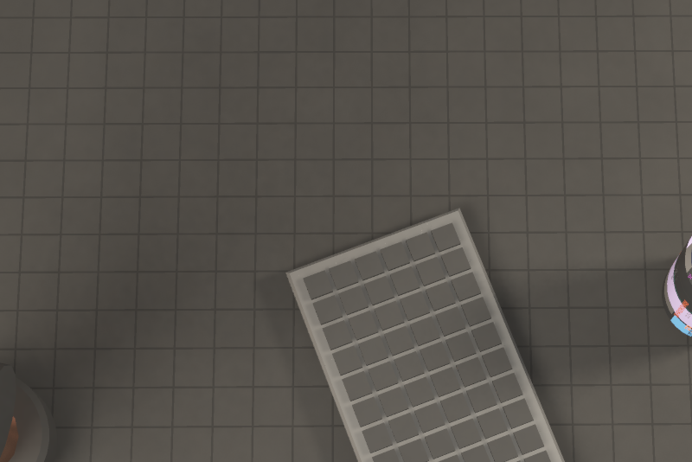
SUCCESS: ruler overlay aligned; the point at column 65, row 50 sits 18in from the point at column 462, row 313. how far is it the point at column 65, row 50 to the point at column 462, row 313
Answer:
Using the given value, 18in.
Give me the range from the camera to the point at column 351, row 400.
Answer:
The camera is 56.5in from the point at column 351, row 400.
